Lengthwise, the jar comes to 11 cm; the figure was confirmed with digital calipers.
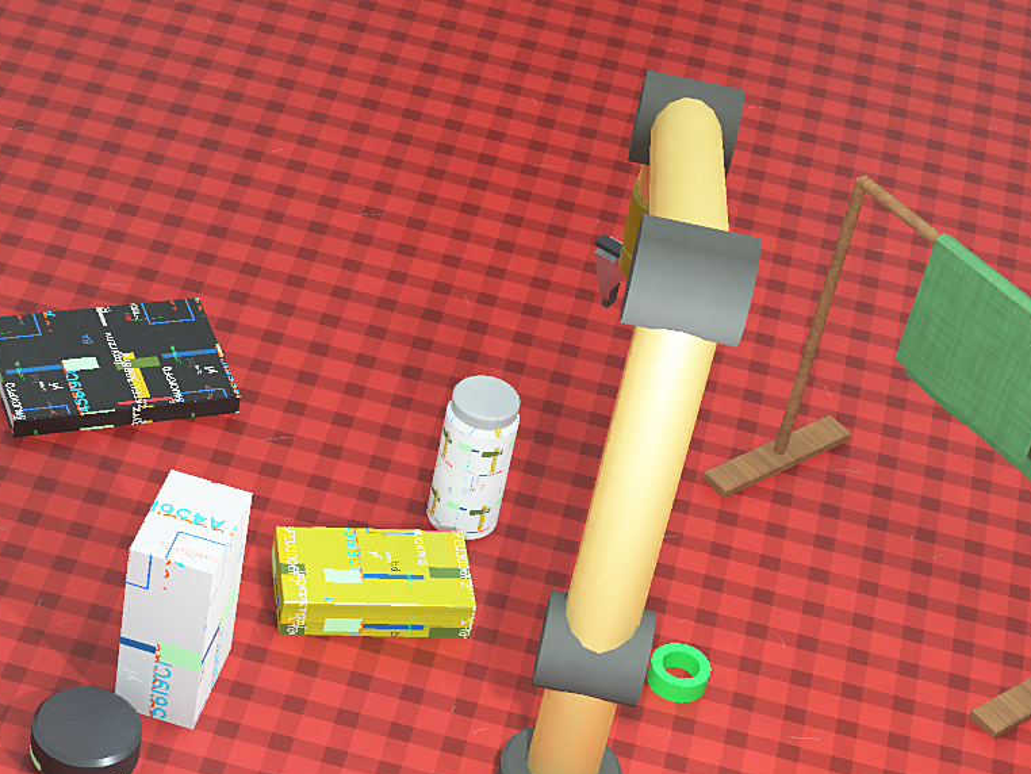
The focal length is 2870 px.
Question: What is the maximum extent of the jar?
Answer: 11 cm

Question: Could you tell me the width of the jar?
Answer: 5 cm

